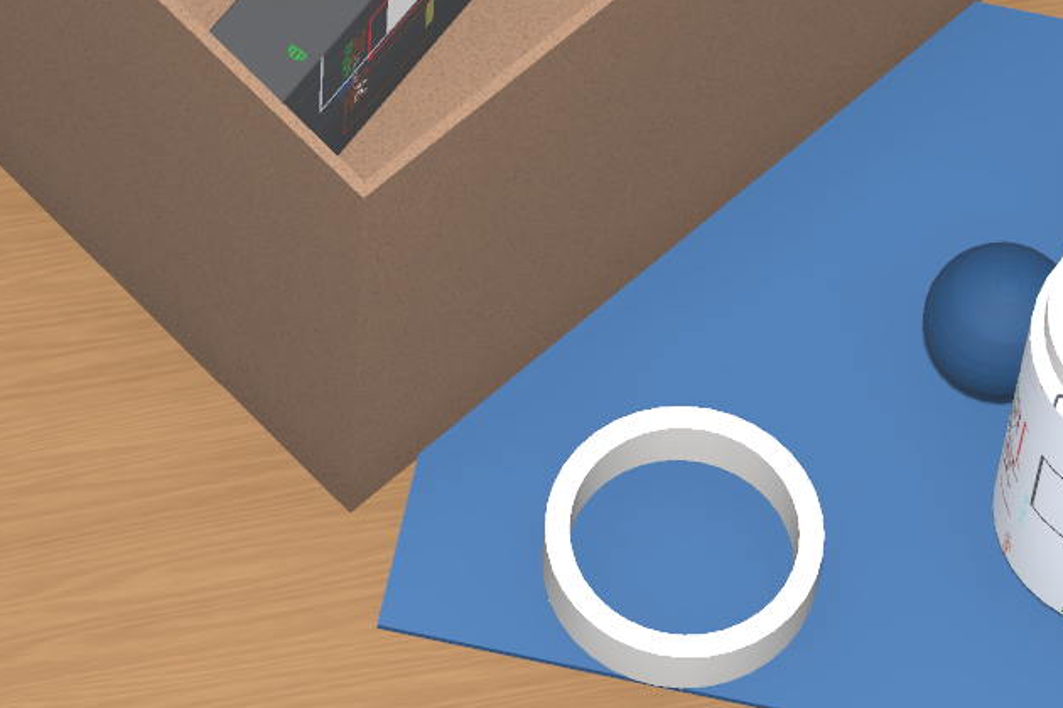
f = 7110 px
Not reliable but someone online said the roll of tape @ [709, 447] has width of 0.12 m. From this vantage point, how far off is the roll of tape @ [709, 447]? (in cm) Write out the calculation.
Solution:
Actual size ~ 9.1 cm
Opposite edges: (546, 530), (820, 564)
Size in the image = sqrt((820 - 546)**2 + (564 - 530)**2) = 276 px
Depth = focal length * actual size / size in the image = 7110 * 9.1 / 276 = 234.4 cm
